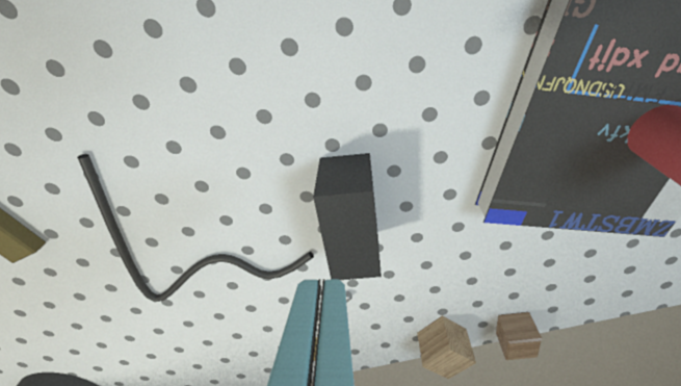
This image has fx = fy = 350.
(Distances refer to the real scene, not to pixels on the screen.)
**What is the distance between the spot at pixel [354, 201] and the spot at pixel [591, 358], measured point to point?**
2024 millimetres

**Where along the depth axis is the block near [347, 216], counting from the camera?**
199 millimetres

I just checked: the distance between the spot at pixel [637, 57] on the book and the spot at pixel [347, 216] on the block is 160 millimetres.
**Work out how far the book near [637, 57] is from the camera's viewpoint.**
154 millimetres

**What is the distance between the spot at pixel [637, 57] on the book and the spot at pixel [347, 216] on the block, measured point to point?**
160 millimetres

